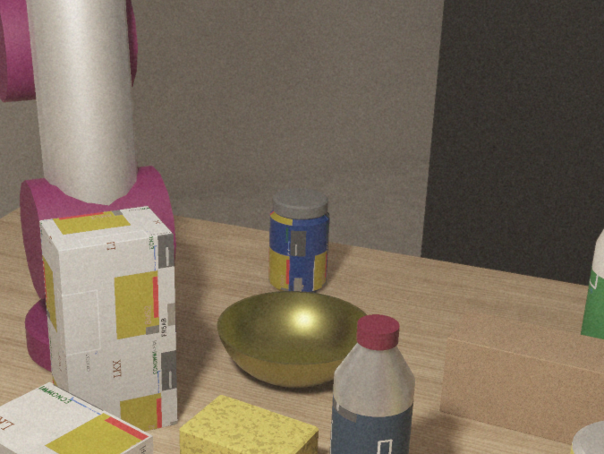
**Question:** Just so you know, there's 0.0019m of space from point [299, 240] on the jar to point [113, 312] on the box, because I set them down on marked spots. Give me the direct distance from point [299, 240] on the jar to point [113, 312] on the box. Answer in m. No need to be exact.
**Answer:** That 0.0019m doesn't fit this picture. I'd estimate 0.31m.

